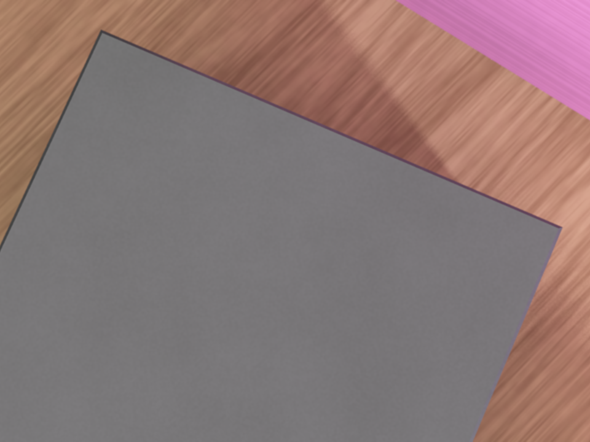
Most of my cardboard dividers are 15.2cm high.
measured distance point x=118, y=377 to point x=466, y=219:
8.5cm.
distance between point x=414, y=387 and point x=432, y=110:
10.9cm.
